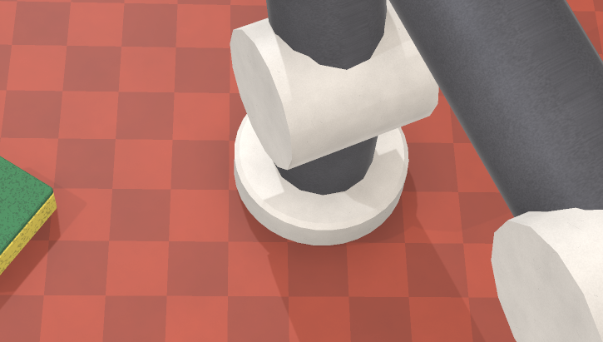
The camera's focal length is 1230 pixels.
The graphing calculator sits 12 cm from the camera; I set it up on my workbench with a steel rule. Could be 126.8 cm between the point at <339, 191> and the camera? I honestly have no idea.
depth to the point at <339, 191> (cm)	98.2
